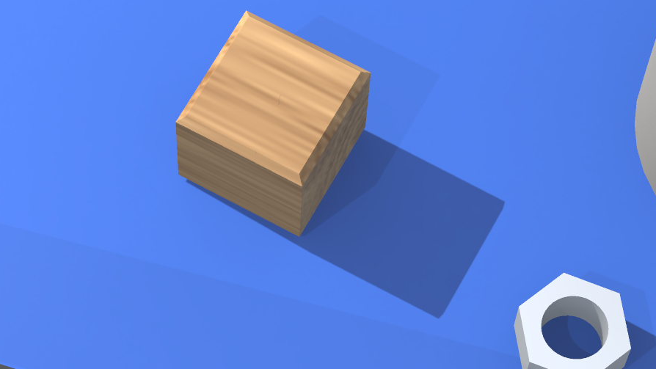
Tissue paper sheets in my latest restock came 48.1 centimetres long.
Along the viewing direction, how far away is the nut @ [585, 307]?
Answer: 50.7 centimetres.
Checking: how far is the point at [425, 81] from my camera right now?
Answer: 53.2 centimetres, roughly.
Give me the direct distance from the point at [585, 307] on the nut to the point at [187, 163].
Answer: They're about 8.1 centimetres apart.
